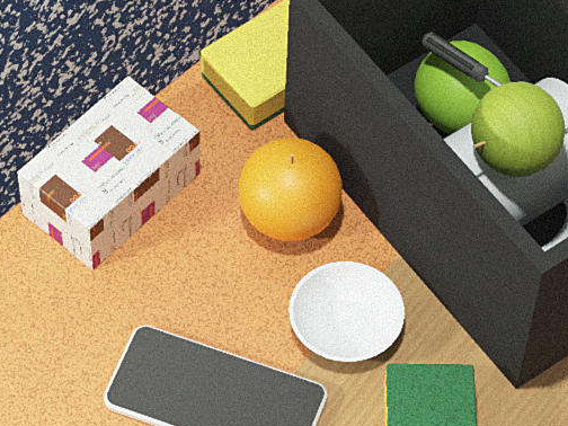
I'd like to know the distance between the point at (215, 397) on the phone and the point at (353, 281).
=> 15 cm
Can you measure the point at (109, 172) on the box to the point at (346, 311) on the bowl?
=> 21 cm
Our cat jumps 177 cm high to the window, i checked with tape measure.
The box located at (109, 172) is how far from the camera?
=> 186 cm
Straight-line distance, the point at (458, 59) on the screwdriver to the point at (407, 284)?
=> 18 cm
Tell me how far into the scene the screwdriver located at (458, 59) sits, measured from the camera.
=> 187 cm
